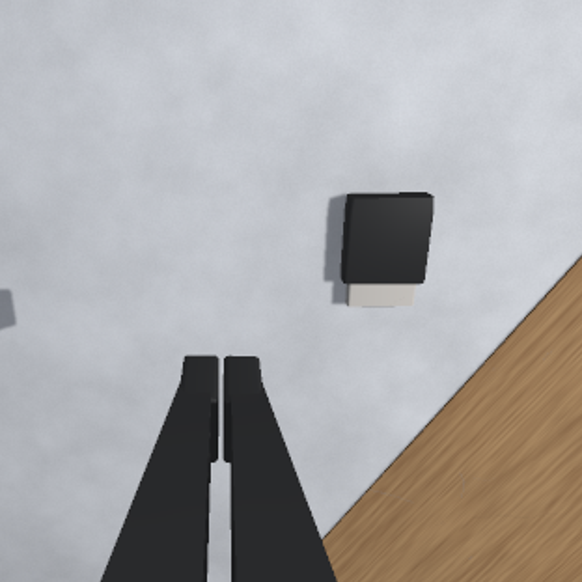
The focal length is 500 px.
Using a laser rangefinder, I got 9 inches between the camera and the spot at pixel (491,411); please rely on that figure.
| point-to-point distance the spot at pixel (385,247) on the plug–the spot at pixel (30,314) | 5 inches |
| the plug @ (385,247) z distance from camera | 7 inches |
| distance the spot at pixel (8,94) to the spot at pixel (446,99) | 6 inches |
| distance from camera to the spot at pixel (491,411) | 9 inches |
